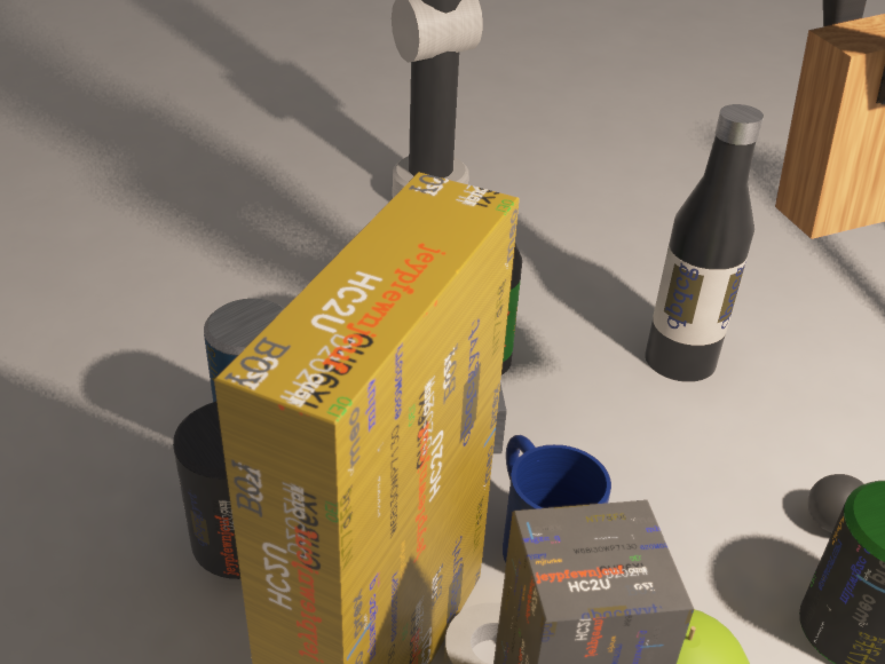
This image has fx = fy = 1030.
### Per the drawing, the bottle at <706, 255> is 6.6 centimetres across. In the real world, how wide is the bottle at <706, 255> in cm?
6.6 centimetres.

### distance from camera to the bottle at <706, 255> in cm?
Approximately 89.1 centimetres.

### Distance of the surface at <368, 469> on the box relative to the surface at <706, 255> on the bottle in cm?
Approximately 51.2 centimetres.

